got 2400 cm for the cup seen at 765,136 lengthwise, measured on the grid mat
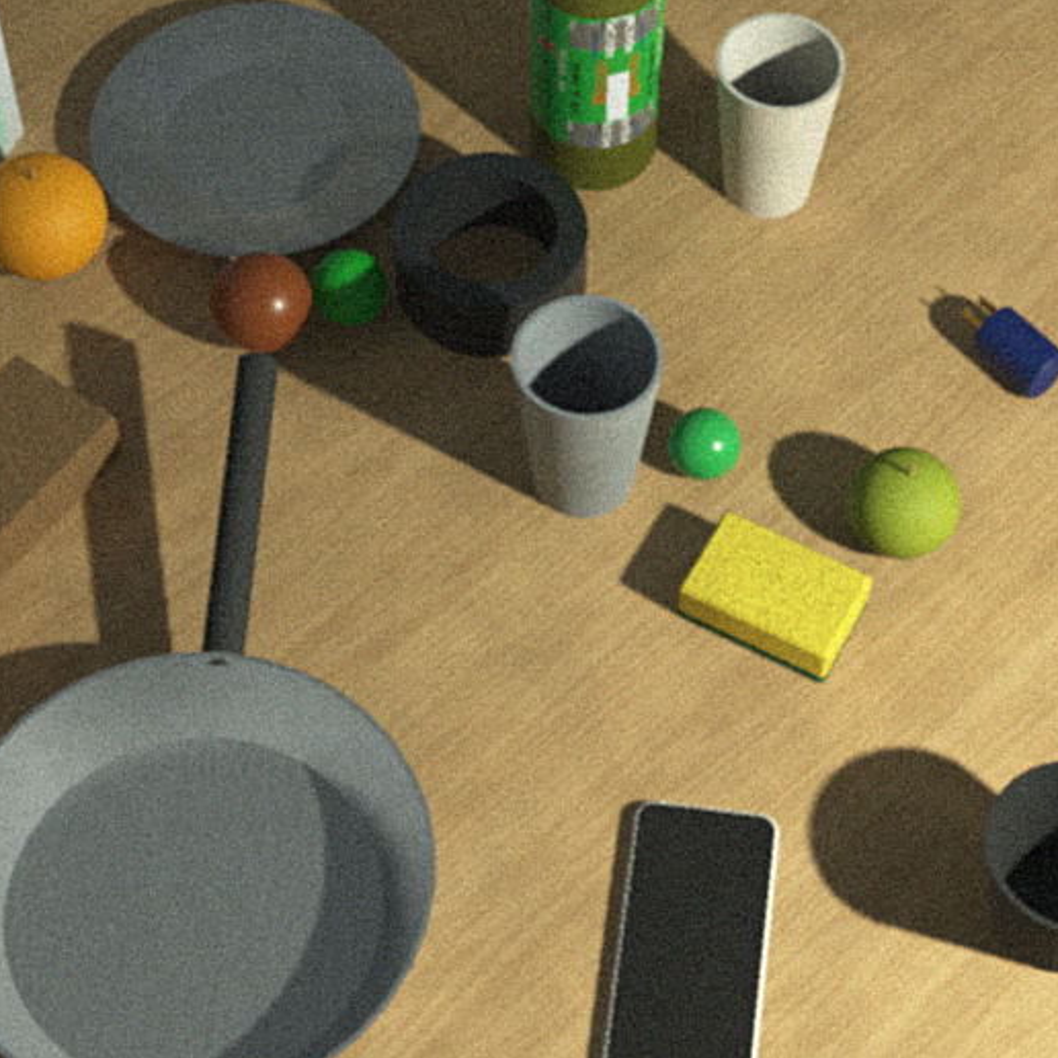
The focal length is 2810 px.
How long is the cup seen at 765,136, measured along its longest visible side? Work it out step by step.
2400 cm can't be right, so I'll go by the picture.
Distance from the camera ≈ 160.9 cm
Opposite edges: (780, 13), (780, 216)
Apparent span = 216 - 13 = 203 px
True span = distance from the camera × apparent span / focal length = 160.9 × 203 / 2810 = 11.6 cm
